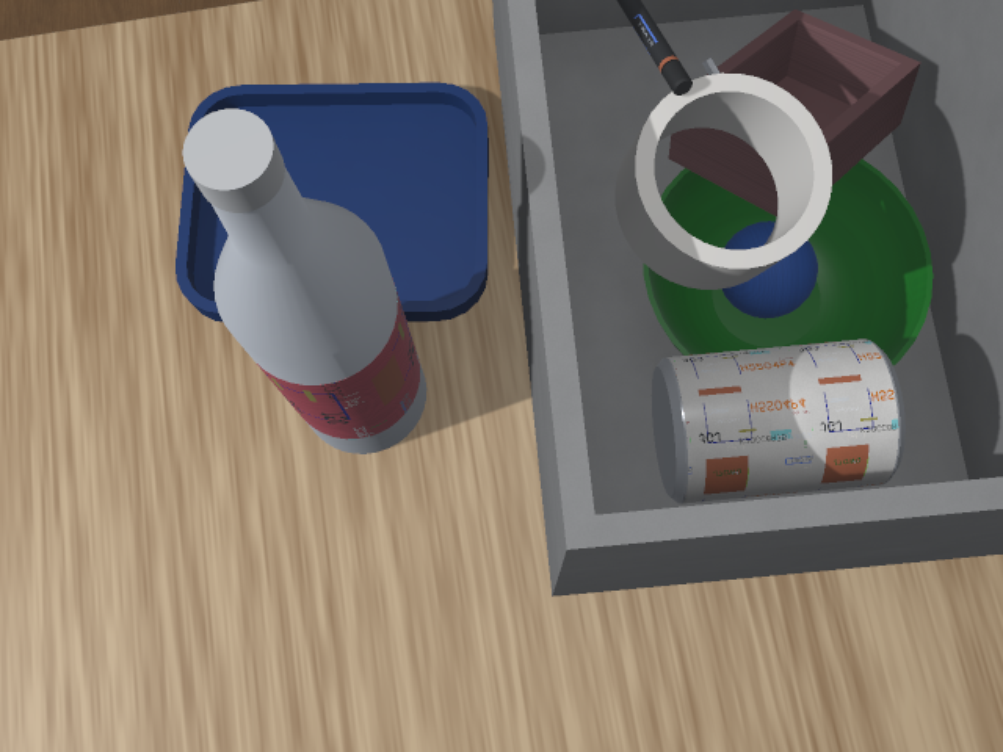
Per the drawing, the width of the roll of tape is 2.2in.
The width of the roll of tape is 2.2in.
